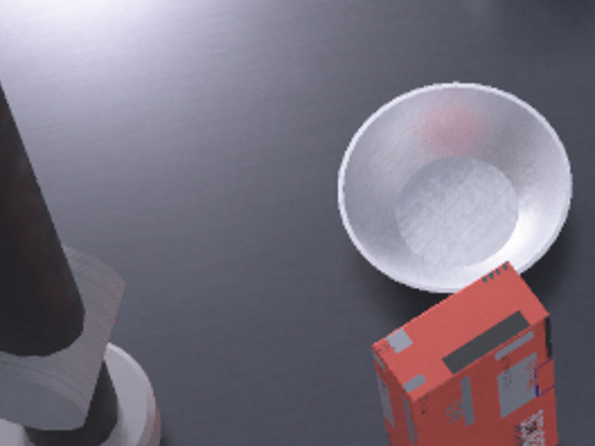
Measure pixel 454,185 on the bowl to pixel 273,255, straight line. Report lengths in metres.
About 0.1 m.
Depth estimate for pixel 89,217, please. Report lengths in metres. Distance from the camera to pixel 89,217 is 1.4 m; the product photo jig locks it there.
1.4 m.
